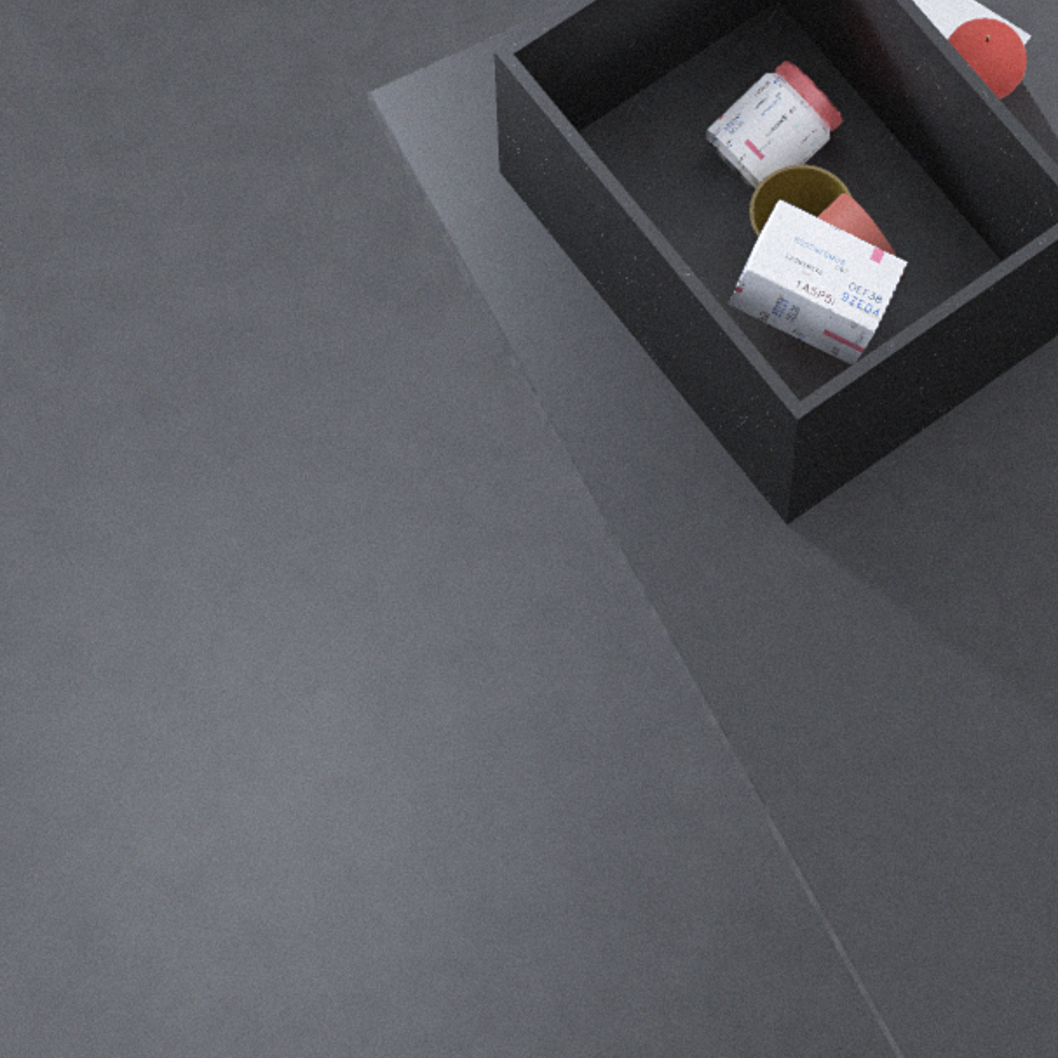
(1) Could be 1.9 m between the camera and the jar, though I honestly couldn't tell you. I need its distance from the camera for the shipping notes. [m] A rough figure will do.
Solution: I'd say 3.8 m.
